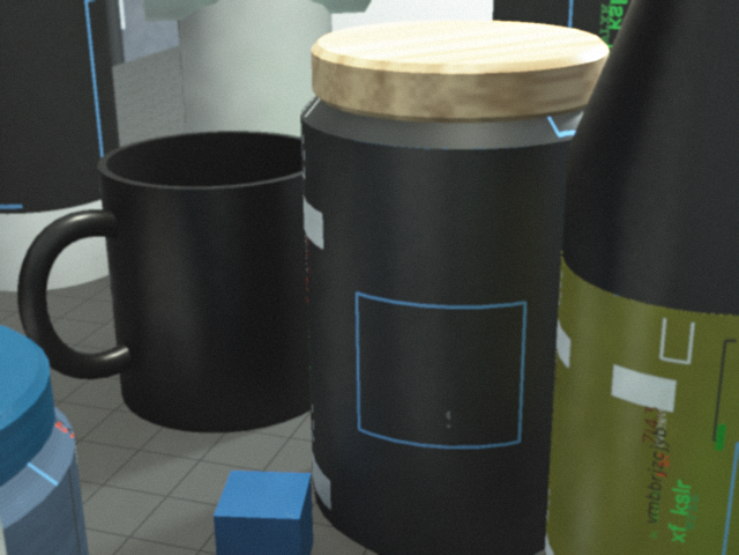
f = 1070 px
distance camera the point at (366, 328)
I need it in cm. Maybe 29.2 cm.
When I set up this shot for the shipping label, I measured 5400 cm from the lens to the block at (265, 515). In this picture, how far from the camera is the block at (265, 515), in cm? I think there's been a mix-up: it looks like 30.2 cm, not 5400 cm.
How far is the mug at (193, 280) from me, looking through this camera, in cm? Somewhere near 37.4 cm.
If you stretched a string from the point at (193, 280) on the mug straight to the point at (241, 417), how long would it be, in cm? 5.6 cm or so.
